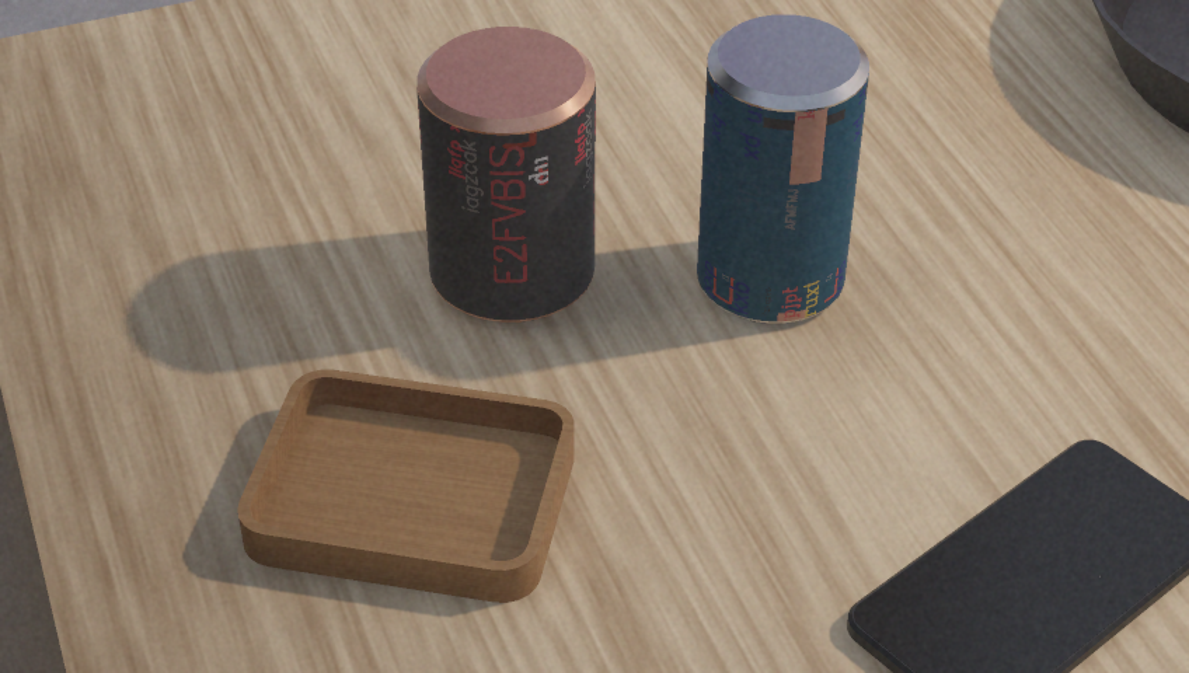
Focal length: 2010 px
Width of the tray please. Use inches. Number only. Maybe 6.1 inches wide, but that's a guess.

4.8

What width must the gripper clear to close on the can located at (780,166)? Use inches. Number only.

2.5

